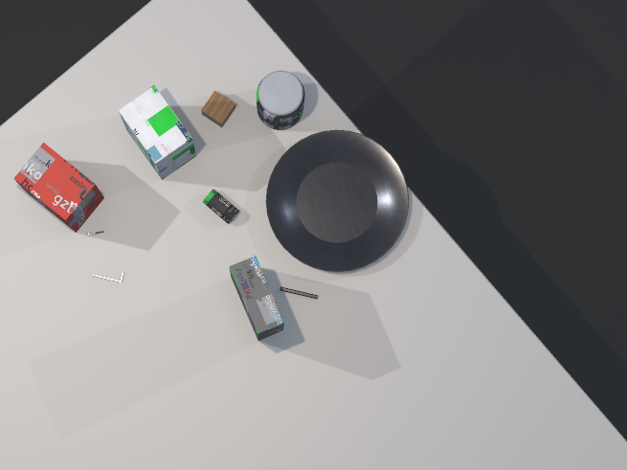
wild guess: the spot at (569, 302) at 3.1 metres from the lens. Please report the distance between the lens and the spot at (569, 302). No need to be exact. Roughly 3.7 metres.
